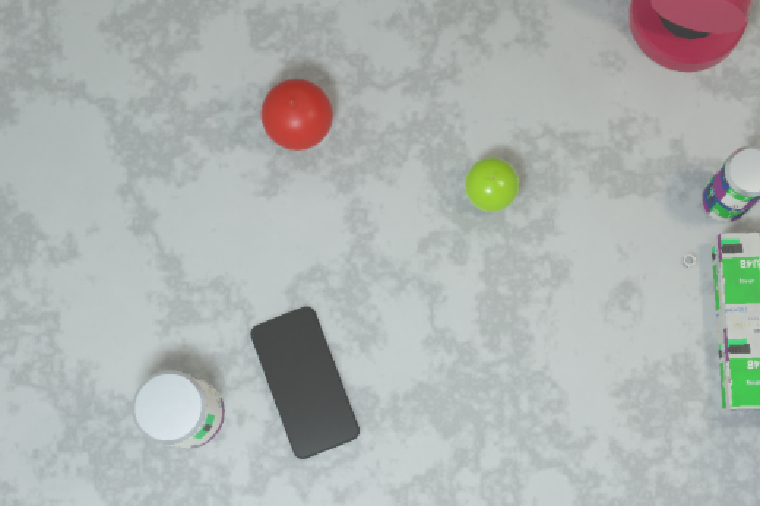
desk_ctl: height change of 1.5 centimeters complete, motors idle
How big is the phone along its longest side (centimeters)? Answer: Around 15 centimeters
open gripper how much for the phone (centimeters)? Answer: Around 7 centimeters
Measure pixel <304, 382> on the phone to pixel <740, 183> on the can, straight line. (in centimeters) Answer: Around 51 centimeters
